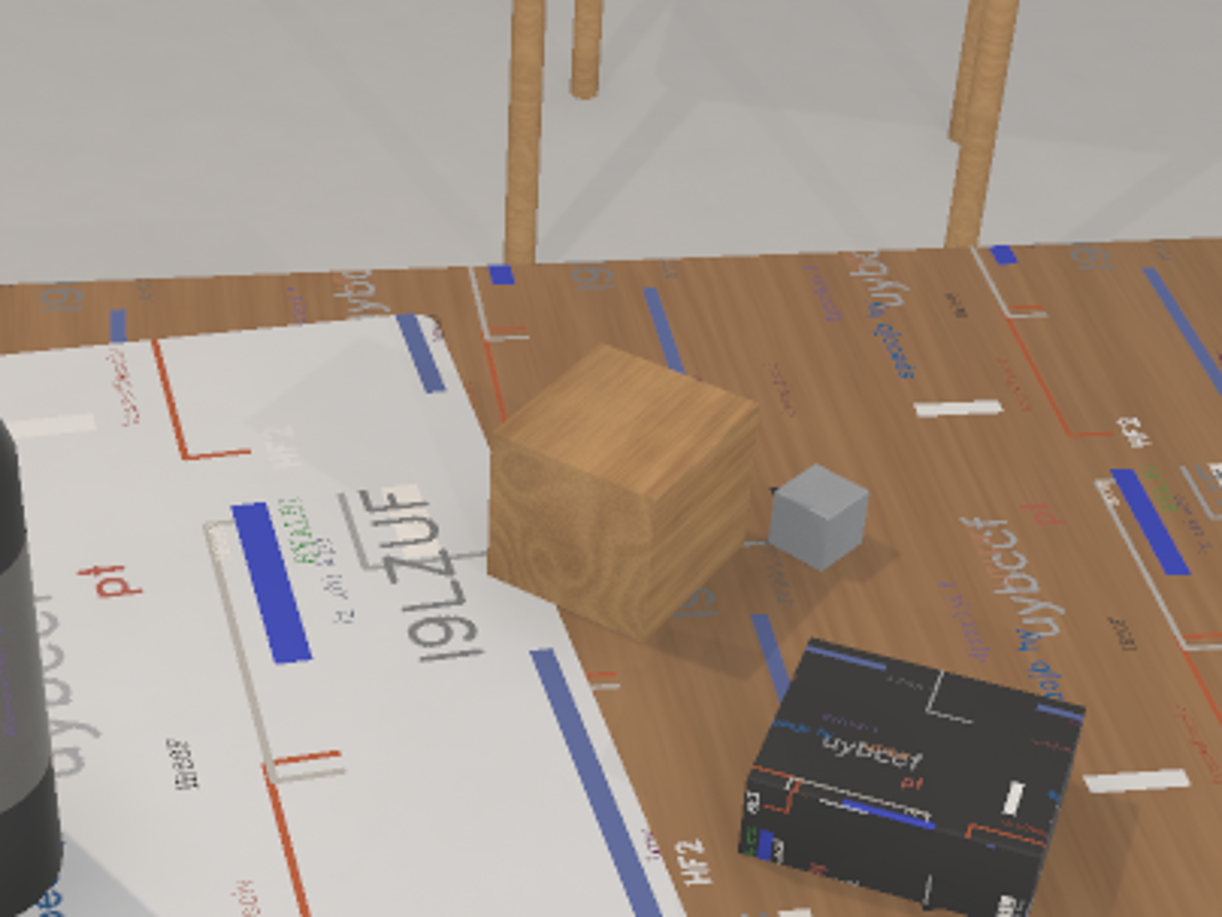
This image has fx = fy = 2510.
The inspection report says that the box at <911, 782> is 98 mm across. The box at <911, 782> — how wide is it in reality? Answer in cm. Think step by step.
Actual size = 9.8 cm (your figure)
Answer: 9.8 cm
